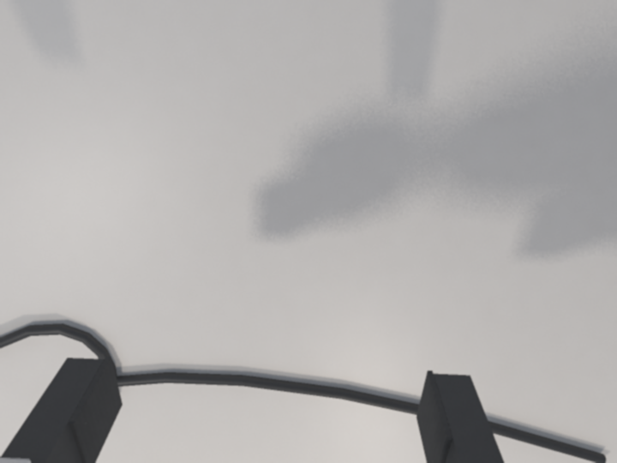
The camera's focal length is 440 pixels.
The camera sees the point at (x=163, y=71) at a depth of 6.9 in.
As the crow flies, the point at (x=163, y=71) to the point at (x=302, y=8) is 2.3 in.
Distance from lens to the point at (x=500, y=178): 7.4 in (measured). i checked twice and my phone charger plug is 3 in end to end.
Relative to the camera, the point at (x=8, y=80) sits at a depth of 7.1 in.
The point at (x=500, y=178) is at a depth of 7.4 in.
